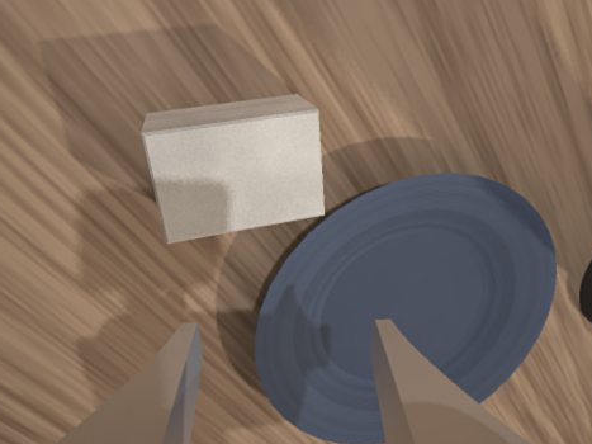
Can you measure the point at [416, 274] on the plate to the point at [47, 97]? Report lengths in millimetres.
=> Approx. 200 millimeters.
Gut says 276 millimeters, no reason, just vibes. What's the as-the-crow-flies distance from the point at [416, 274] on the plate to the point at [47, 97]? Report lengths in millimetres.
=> Approx. 200 millimeters.
